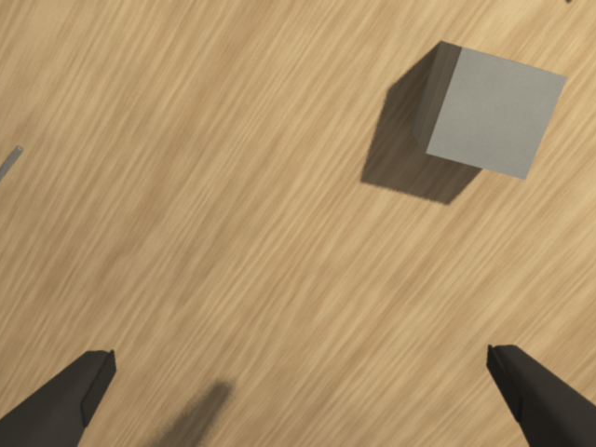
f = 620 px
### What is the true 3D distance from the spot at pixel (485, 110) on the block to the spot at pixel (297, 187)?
85 millimeters.

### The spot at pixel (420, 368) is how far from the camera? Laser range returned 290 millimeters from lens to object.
290 millimeters.

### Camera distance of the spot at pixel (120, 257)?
274 millimeters.

